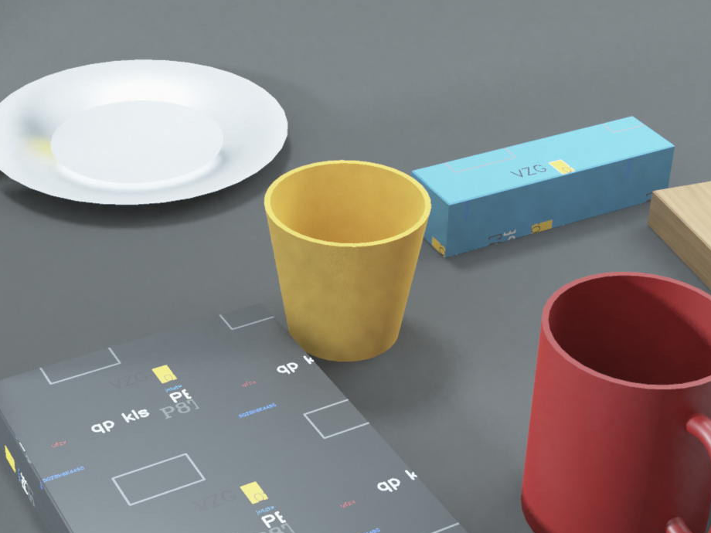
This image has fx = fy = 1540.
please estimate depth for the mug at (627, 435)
Around 679 millimetres
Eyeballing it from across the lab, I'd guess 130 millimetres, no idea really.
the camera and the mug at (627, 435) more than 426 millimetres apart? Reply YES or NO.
YES
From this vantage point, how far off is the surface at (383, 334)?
Around 851 millimetres
